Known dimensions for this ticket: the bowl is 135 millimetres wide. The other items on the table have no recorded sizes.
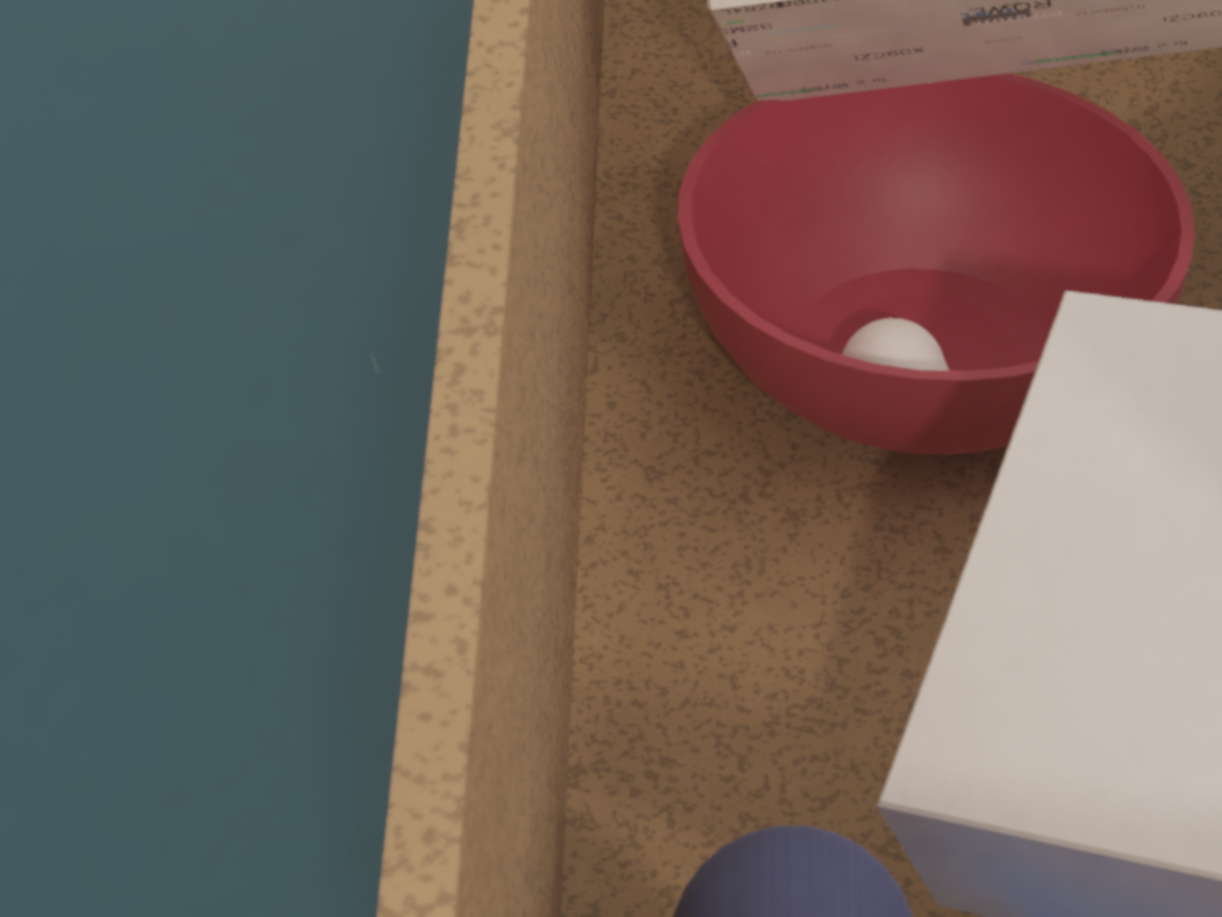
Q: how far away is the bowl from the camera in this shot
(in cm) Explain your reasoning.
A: Physical size = 13.5 cm (given)
Edge pixels: (695, 294), (1193, 241)
Apparent size = sqrt((1193 - 695)^2 + (294 - 241)^2) = 501 px
Focal length ≈ 3000 px
Distance = focal length * physical size / apparent size = 3000 * 13.5 / 501 = 80.8 cm
